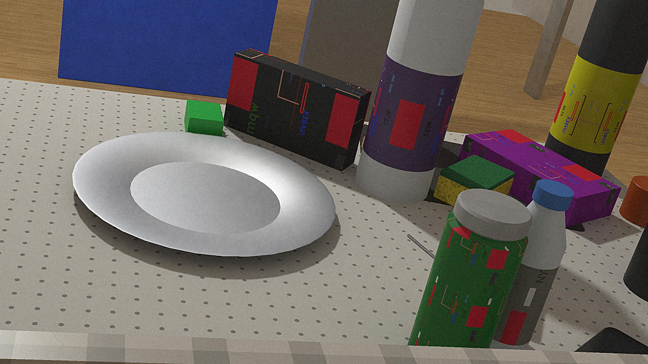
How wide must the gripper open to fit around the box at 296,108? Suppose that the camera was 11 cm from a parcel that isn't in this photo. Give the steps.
Depth ~ 97.6 cm
Edges: (280, 147), (308, 69)
Apparent size = sqrt((308 - 280)**2 + (147 - 69)**2) = 83 px
Focal length ~ 810 px
Actual size = depth * apparent size / focal length = 97.6 * 83 / 810 = 10.0 cm
